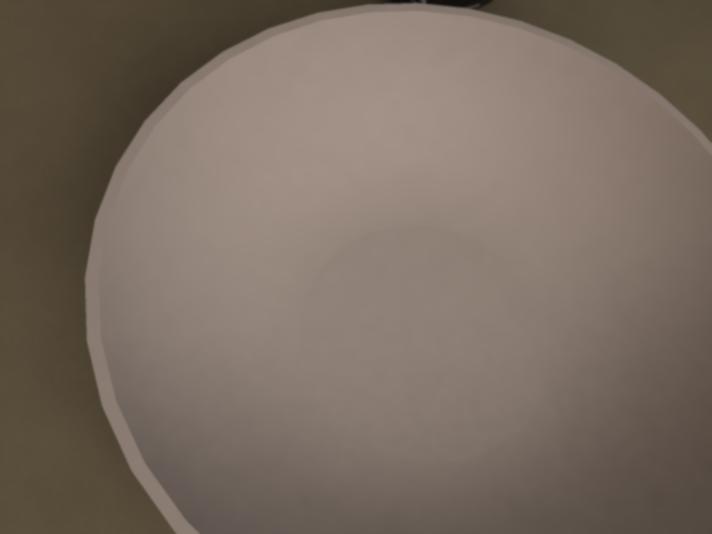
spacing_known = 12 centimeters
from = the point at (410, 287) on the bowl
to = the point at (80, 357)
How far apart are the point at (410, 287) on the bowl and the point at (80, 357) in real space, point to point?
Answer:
Straight line: 12 centimeters.
